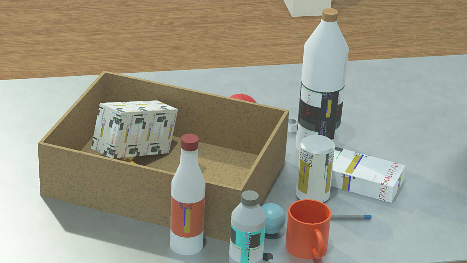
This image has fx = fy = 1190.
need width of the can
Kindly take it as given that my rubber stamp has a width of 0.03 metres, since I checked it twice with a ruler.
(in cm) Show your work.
Depth ~ 227.2 cm
Endpoints: (298, 166), (331, 169)
Apparent span = sqrt((331 - 298)**2 + (169 - 166)**2) = 33 px
True span = depth * apparent span / focal length = 227.2 * 33 / 1190 = 6.3 cm
